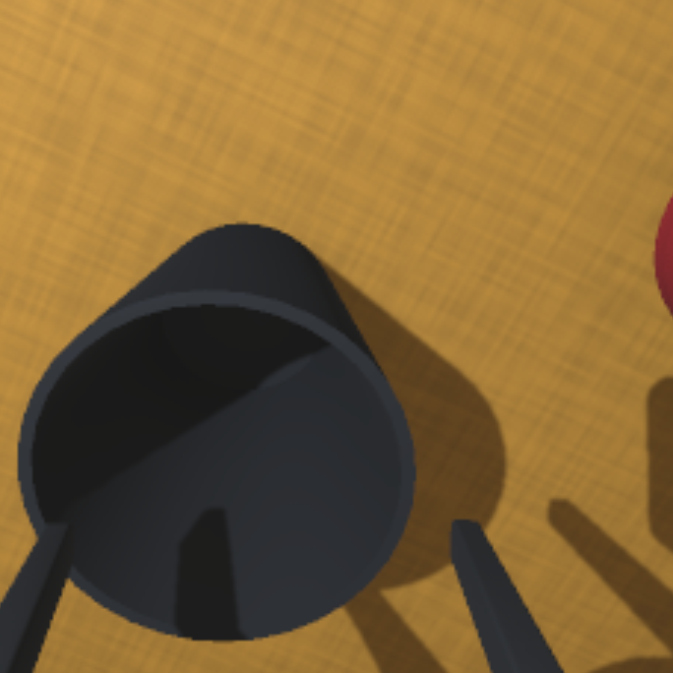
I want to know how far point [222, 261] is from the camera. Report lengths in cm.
That's 17.1 centimeters.
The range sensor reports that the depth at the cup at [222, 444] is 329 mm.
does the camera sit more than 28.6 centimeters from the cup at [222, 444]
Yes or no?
Yes.
